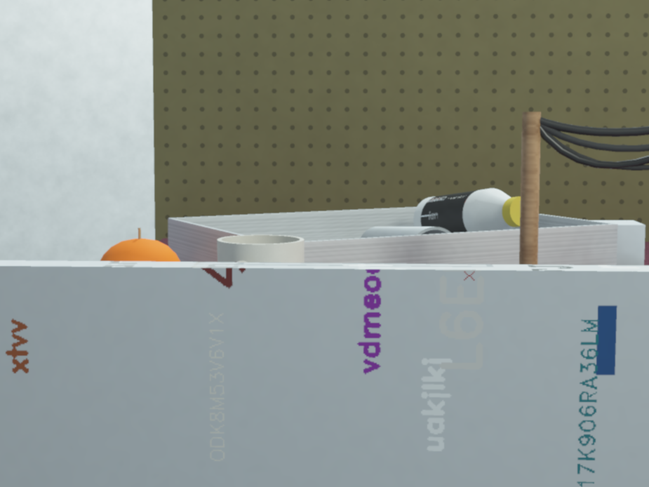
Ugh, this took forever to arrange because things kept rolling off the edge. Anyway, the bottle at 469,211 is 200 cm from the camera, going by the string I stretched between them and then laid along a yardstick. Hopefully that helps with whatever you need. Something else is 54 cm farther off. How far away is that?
254 cm.
